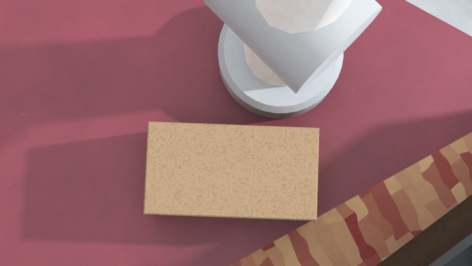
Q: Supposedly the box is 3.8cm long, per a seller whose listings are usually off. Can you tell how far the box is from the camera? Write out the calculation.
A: Actual size ≈ 10.9 cm
Edges: (145, 168), (317, 174)
Apparent size = √((317 - 145)² + (174 - 168)²) = 172 px
Focal length ≈ 820 px
Depth = focal length × actual size / apparent size = 820 × 10.9 / 172 = 52.0 cm
